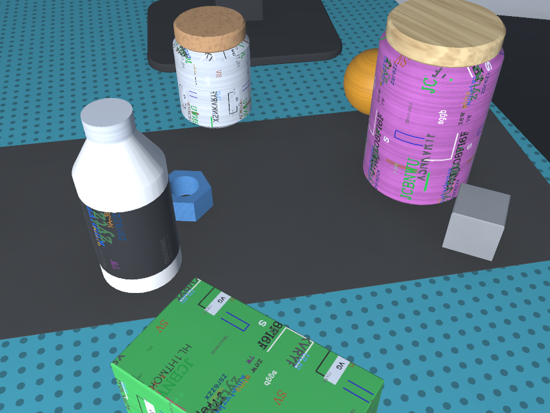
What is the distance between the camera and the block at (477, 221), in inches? 16.4 in
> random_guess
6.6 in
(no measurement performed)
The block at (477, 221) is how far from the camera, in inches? 16.4 in
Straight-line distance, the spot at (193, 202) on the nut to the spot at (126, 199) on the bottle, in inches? 4 in
